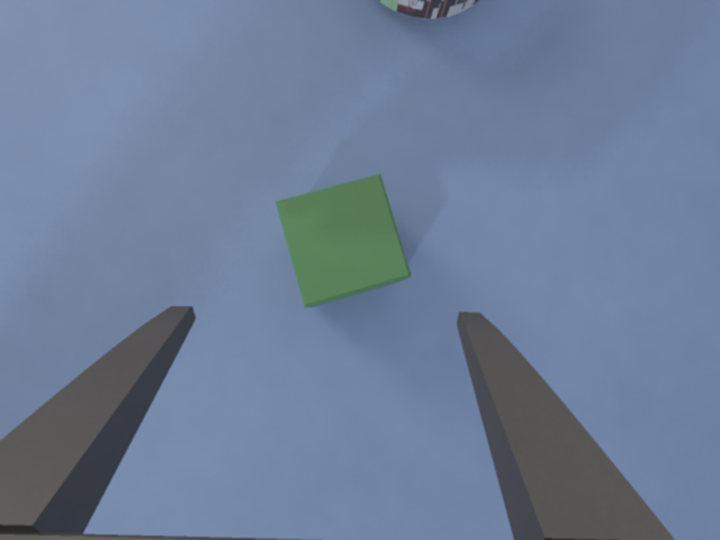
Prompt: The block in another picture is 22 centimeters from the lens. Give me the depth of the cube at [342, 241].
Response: 14.5 centimeters.

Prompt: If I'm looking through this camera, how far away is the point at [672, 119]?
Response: 20.6 centimeters.

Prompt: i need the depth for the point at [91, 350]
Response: 17.9 centimeters.

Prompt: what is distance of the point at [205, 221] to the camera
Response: 18.8 centimeters.

